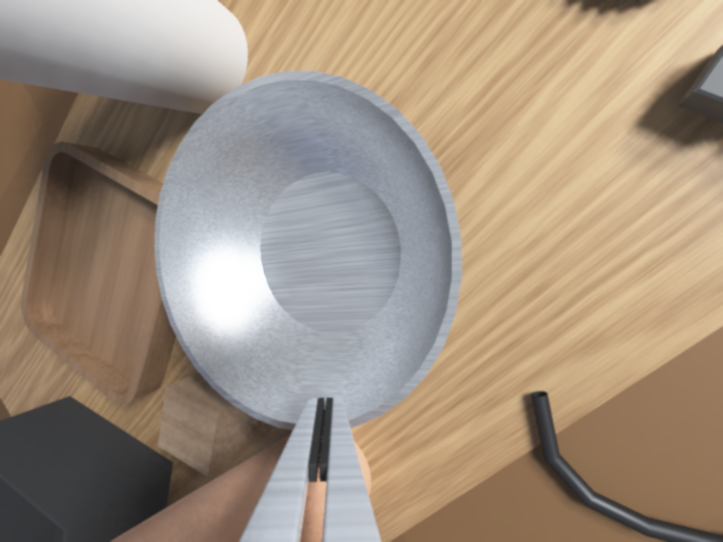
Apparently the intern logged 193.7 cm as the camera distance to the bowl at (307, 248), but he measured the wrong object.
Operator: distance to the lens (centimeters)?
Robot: I'd say 18.8 cm.
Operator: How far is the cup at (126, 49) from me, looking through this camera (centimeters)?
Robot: 14.2 cm, roughly.
